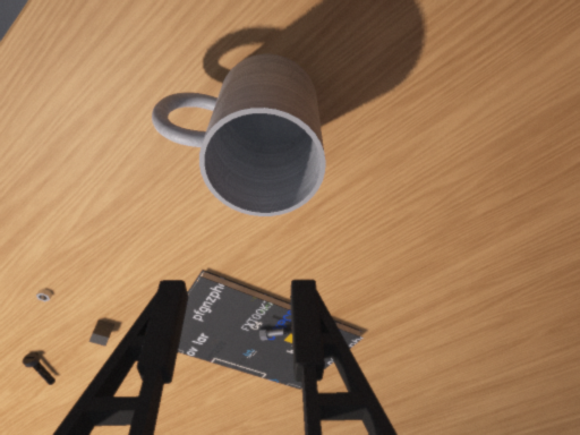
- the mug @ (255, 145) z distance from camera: 32.5 cm
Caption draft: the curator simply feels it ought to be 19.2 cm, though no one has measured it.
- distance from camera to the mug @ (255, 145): 32.5 cm
